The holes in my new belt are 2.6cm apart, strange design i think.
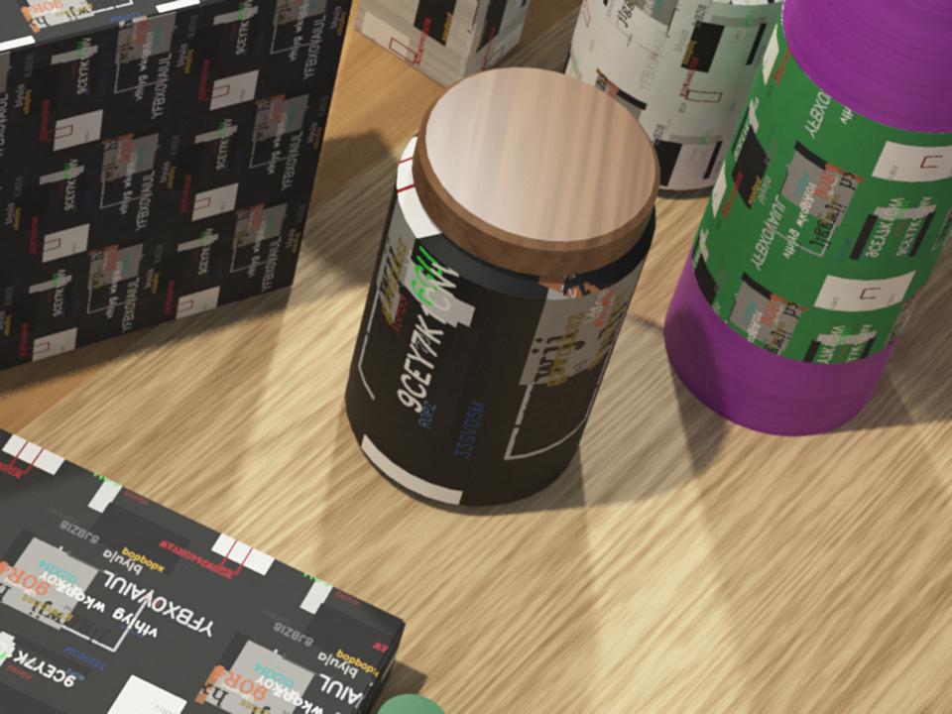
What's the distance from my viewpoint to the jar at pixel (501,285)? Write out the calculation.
Physical span: about 7.7 cm
Edges: (379, 246), (621, 327)
Span in pixels = sqrt((621 - 379)^2 + (327 - 246)^2) = 255 px
Focal length: about 2740 px
Distance = focal length * physical span / span in pixels = 2740 * 7.7 / 255 = 82.7 cm
